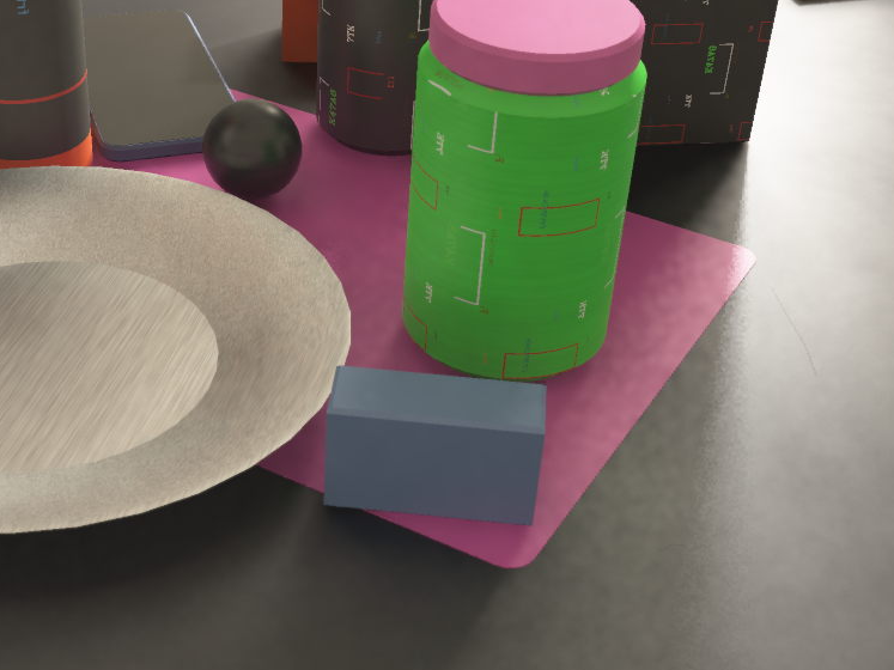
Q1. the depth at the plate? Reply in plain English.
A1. Around 578 mm.

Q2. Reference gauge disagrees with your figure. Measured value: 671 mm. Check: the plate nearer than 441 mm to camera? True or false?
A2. False.

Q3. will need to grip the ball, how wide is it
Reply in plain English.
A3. 48 mm

